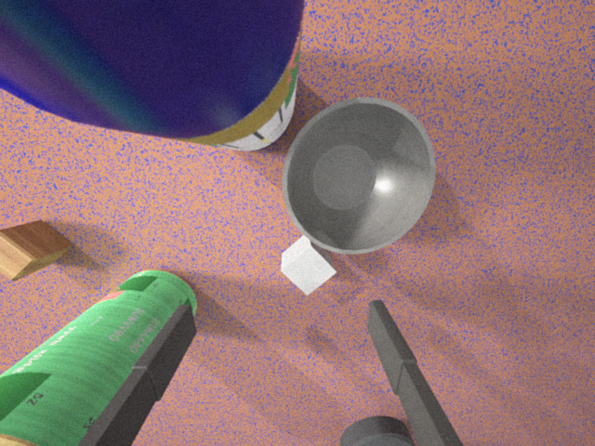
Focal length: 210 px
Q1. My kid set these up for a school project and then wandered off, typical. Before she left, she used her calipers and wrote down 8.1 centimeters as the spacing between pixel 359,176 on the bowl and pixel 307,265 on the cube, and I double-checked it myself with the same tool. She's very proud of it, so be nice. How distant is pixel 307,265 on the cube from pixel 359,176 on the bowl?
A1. 8.1 centimeters

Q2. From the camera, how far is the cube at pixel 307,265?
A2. Approximately 15.8 centimeters

